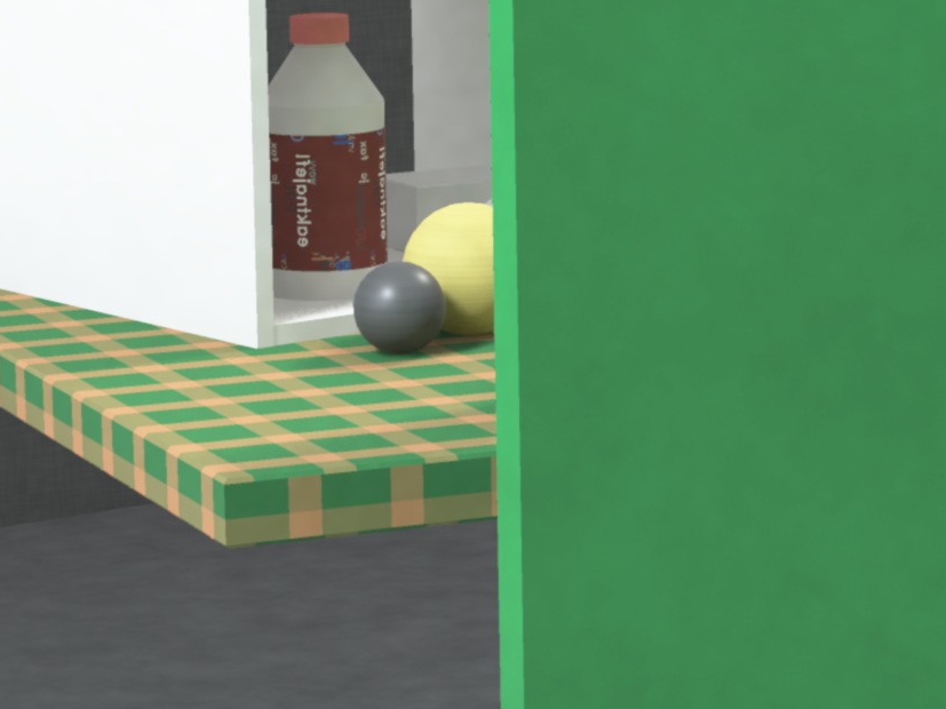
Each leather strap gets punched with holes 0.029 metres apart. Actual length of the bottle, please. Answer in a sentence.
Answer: That's around 0.15 metres.
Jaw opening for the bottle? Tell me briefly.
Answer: Somewhere near 0.06 metres.
